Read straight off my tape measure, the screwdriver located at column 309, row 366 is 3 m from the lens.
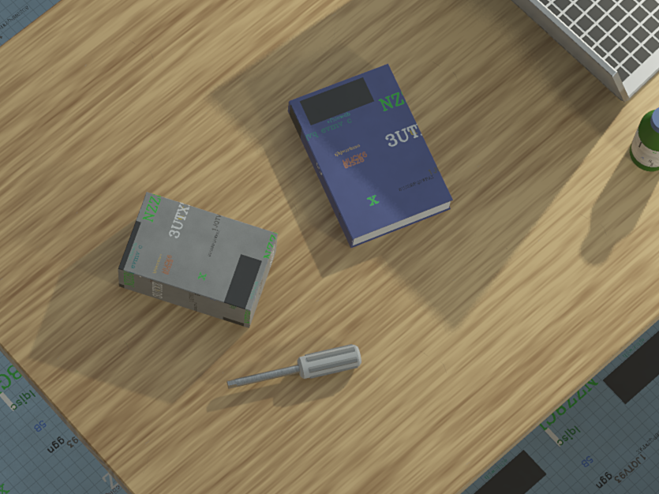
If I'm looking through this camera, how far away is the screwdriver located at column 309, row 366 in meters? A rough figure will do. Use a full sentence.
Seen from the camera, the screwdriver located at column 309, row 366 lies at a depth of 3 m.
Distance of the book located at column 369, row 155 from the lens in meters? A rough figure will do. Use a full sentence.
Relative to the camera, the book located at column 369, row 155 sits at a depth of 3.1 m.
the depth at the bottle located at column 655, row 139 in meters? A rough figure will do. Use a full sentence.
The bottle located at column 655, row 139 has a depth from the camera of 3.1 m.
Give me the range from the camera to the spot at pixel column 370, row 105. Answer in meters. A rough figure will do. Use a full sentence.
Seen from the camera, the spot at pixel column 370, row 105 lies at a depth of 3.1 m.
